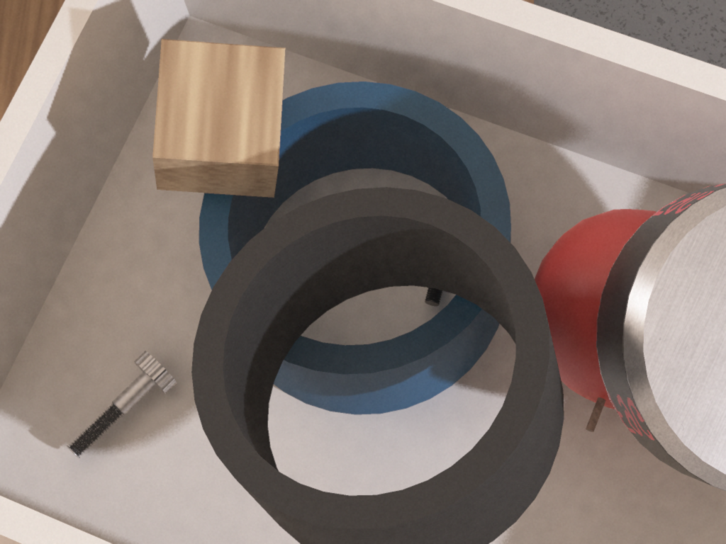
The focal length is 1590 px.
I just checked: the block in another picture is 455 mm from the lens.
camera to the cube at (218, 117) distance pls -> about 450 mm
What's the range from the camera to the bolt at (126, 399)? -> about 502 mm
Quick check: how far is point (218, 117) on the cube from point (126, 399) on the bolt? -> about 105 mm
